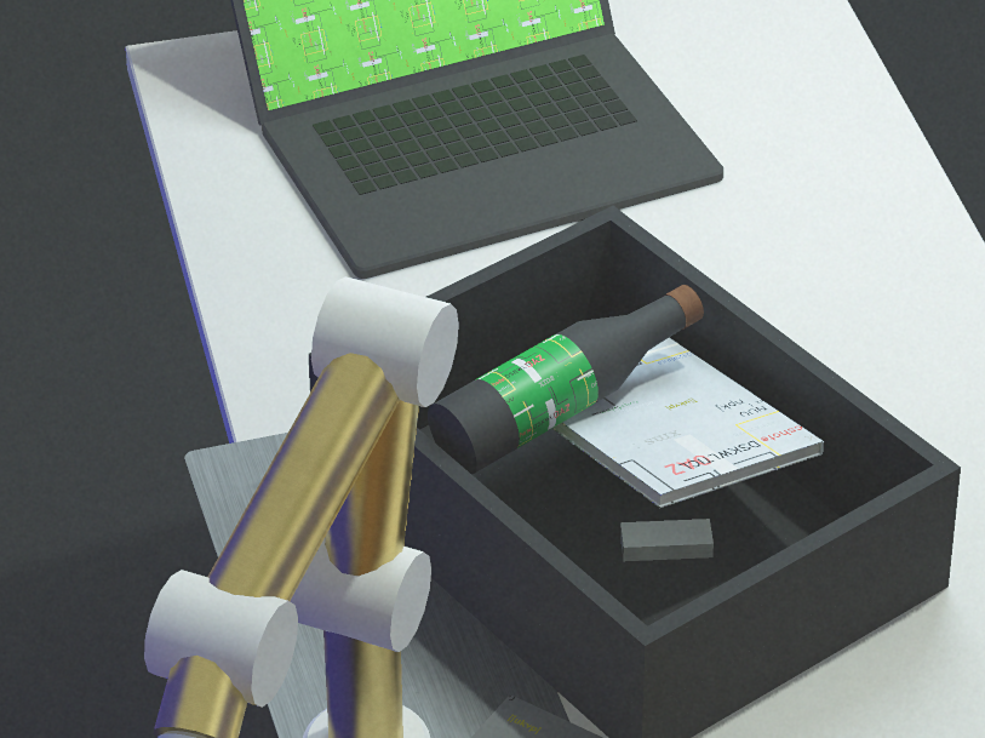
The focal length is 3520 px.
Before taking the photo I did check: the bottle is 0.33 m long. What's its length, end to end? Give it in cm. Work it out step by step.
Actual size ≈ 33.0 cm (from the question)
No estimate is needed, so the answer is 33.0 cm.
